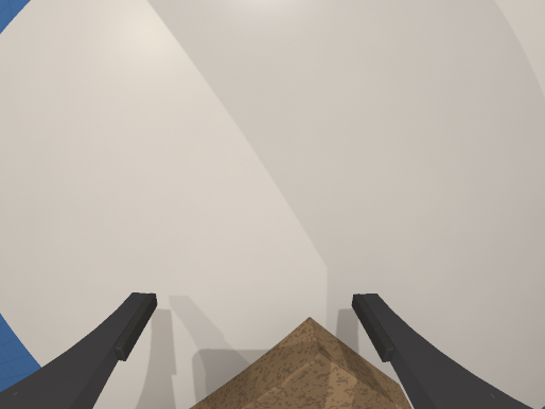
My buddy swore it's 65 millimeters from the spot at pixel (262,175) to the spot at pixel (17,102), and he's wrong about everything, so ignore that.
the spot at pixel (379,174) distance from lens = 97 millimeters
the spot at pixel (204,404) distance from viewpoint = 108 millimeters
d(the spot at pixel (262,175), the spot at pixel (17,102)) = 108 millimeters
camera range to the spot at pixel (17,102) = 85 millimeters
